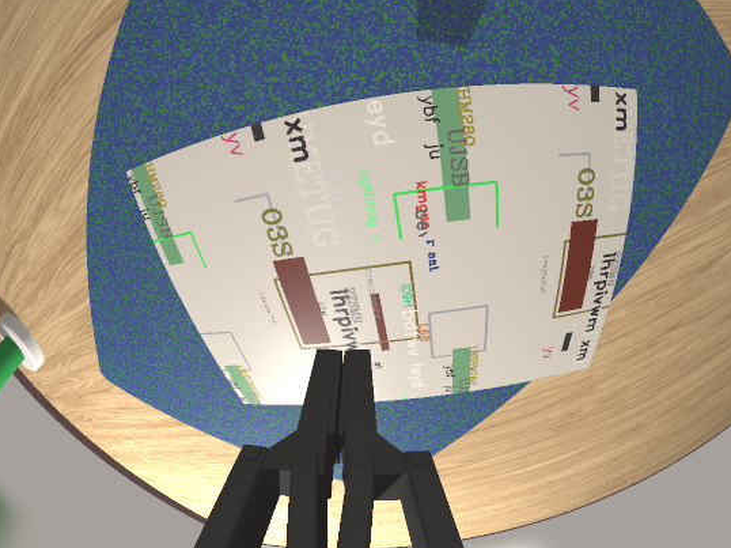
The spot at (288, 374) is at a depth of 23.6 cm.
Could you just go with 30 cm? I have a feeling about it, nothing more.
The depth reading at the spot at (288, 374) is 23.6 cm.
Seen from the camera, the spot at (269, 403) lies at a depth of 25.9 cm.
